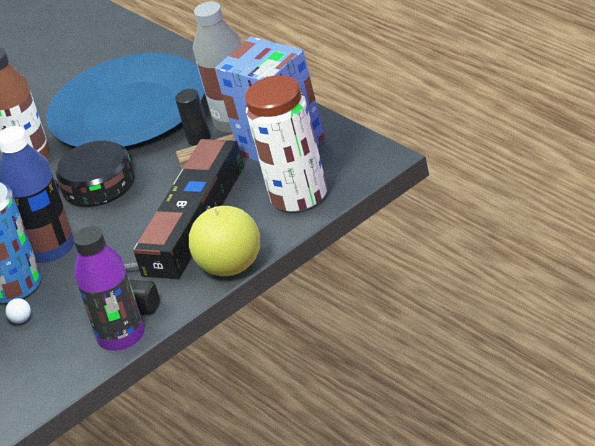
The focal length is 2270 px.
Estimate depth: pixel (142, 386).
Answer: 10.9 ft
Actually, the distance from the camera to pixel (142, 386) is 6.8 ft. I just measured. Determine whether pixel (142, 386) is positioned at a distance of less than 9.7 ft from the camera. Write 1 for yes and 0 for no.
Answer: 1
